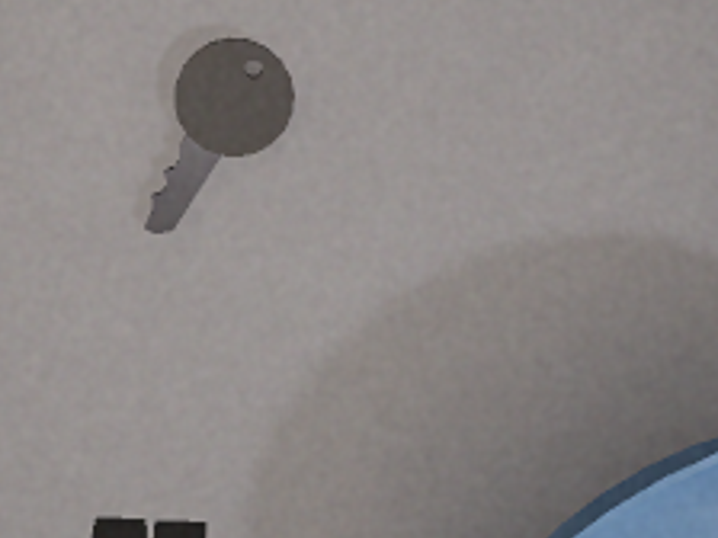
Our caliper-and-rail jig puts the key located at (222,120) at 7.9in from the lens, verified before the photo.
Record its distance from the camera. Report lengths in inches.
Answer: 7.9in
